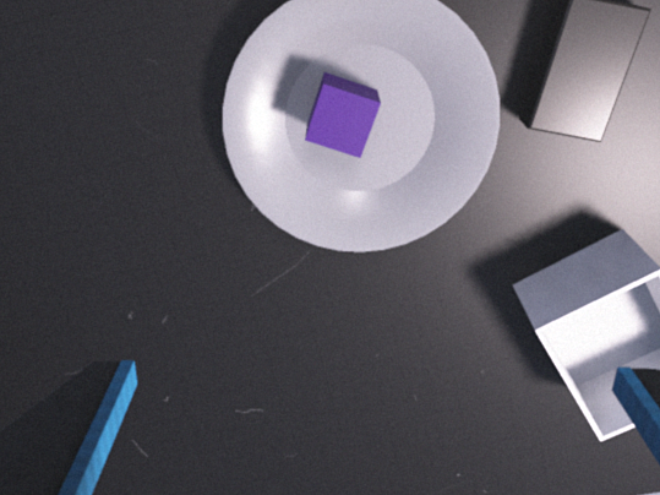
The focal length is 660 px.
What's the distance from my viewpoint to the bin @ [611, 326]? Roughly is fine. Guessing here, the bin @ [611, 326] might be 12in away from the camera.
16in

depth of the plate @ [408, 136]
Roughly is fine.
14in

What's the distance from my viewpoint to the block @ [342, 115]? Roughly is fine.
13in

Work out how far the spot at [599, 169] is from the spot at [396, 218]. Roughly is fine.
5in

